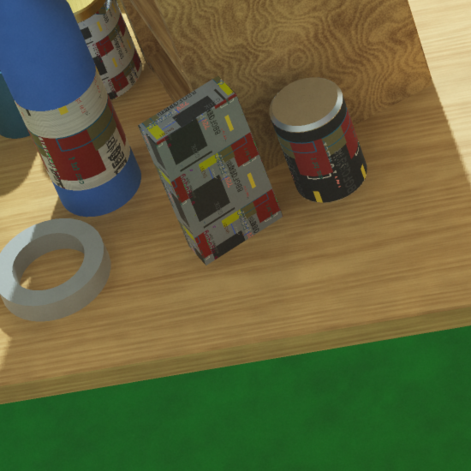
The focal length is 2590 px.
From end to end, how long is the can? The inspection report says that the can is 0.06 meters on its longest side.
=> 0.06 meters.
